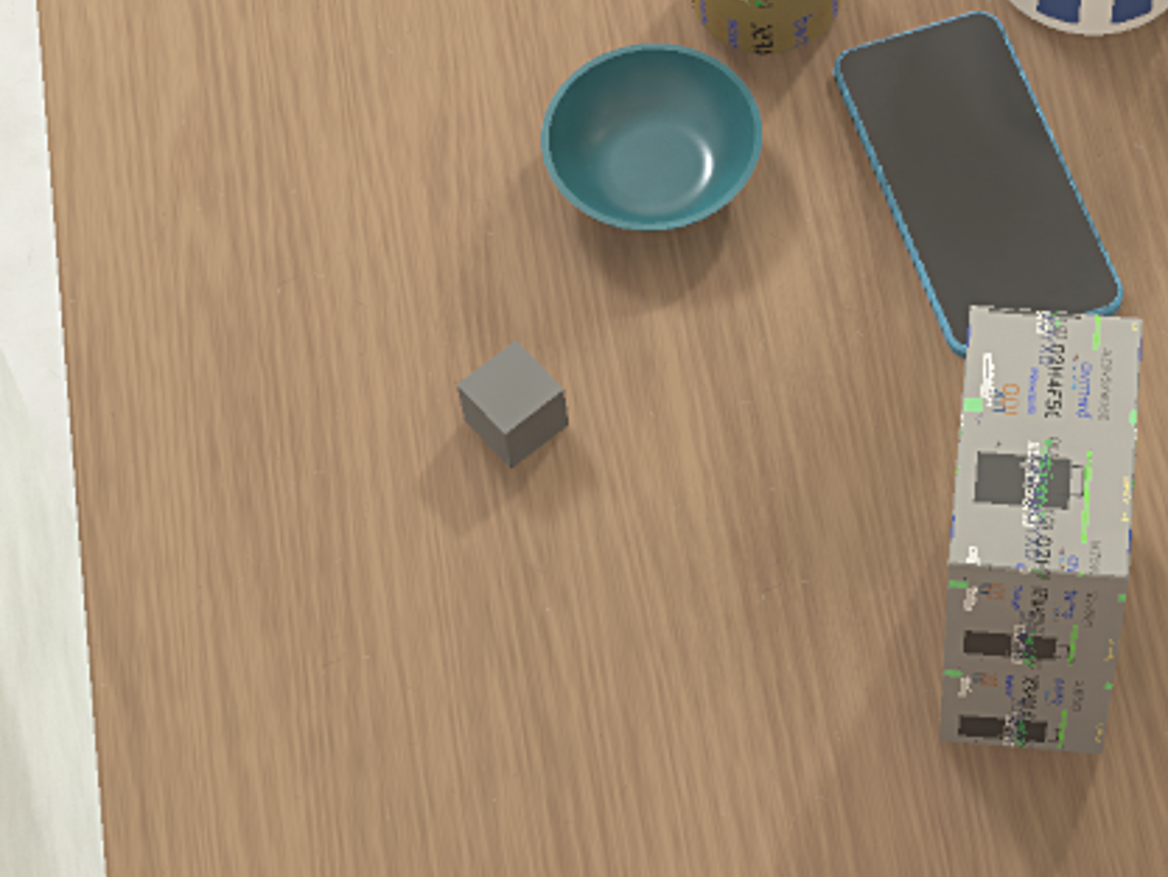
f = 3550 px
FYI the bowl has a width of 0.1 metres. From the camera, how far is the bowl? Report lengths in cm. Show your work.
True size = 10.0 cm (your figure)
Opposite edges: (541, 137), (760, 137)
Size in the image = 760 - 541 = 219 px
Depth = focal length * true size / size in the image = 3550 * 10.0 / 219 = 162.1 cm
